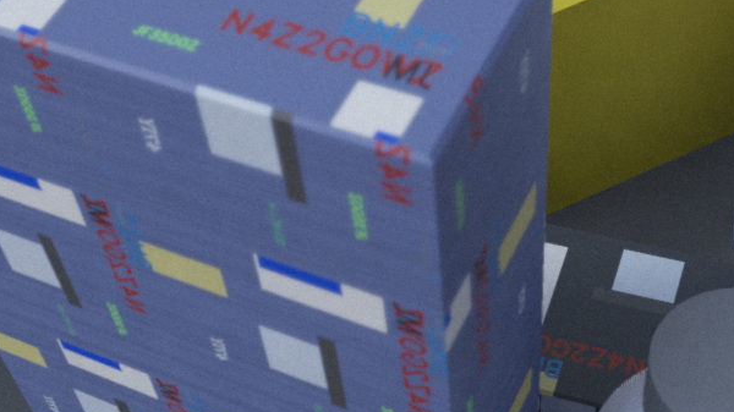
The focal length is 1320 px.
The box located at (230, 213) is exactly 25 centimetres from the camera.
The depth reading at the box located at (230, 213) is 25 centimetres.
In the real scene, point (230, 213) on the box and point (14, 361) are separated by 14 centimetres, point to point.
